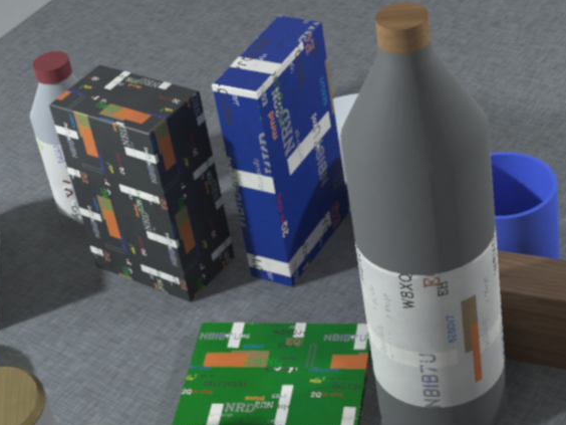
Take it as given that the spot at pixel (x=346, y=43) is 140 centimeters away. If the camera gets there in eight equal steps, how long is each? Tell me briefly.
It works out to 17.5 centimeters.

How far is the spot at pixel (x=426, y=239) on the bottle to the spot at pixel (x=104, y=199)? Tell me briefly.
I get 34.5 centimeters.

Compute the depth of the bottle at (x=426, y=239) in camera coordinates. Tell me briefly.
It's 84.8 centimeters away.

